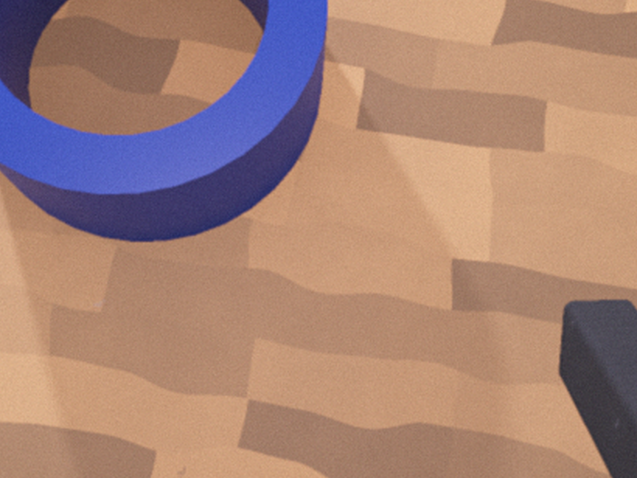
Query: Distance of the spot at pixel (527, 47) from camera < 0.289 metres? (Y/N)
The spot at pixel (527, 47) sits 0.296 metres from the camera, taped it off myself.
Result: N
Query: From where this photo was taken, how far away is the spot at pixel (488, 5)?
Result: That's 0.299 metres.
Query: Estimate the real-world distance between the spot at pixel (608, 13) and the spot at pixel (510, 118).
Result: 0.051 metres
